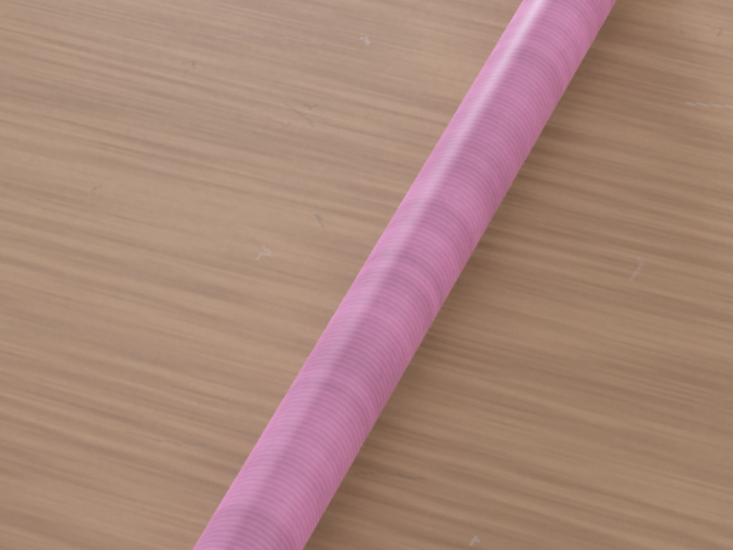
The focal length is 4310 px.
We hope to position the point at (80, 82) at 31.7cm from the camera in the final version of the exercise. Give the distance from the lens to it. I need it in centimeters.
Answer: Approx. 42cm
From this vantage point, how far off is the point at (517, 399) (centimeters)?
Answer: Approx. 37.7cm
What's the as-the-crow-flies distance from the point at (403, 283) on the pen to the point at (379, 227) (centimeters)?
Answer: Approx. 2cm
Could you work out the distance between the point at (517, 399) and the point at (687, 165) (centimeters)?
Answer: Approx. 3.9cm
